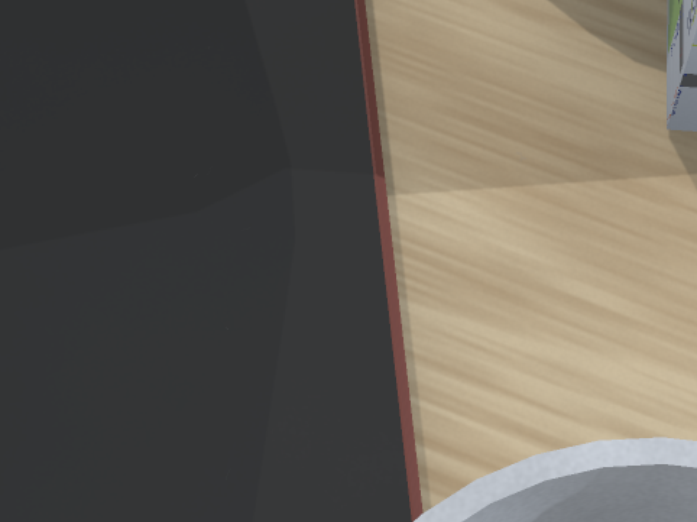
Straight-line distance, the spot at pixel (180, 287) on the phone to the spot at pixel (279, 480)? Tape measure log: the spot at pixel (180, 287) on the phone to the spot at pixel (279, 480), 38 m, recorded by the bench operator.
It looks closer to 38 mm, so I'd double-check that 38 m.
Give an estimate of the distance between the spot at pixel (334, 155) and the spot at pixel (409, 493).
63 mm.
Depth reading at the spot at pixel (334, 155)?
284 mm.
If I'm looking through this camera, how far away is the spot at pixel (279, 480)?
259 mm.
